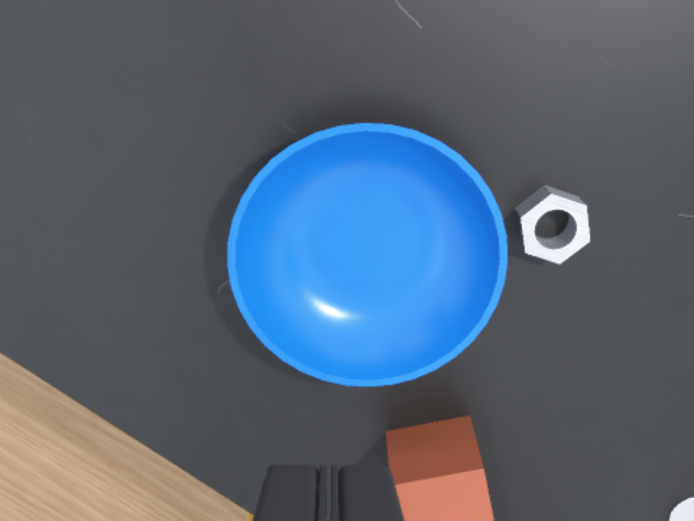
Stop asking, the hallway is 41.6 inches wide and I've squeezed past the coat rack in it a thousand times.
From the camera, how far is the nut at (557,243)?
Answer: 14 inches
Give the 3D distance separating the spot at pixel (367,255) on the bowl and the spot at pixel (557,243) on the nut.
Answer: 3 inches
